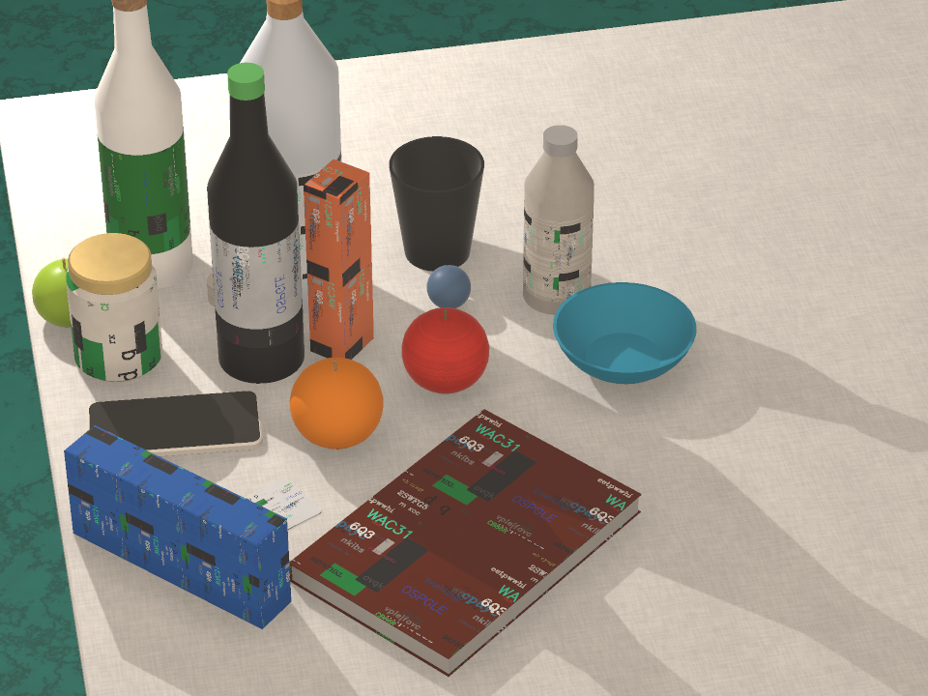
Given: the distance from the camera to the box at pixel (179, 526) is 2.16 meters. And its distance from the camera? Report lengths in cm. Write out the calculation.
Distance ≈ 216.0 cm (as stated)
No estimate is needed, so the answer is 216.0 cm.
